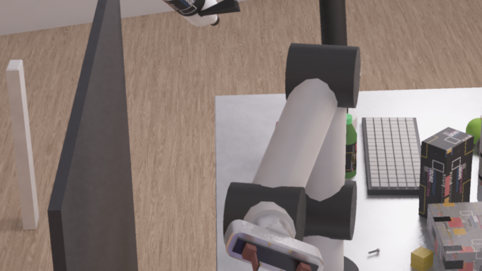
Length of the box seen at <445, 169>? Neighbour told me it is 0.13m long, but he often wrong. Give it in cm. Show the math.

Distance ~ 248.8 cm
Endpoints: (444, 202), (448, 126)
Span in the image = sqrt((448 - 444)**2 + (202 - 126)**2) = 76 px
Focal length ~ 1230 px
Real span = distance * span in the image / focal length = 248.8 * 76 / 1230 = 15.4 cm
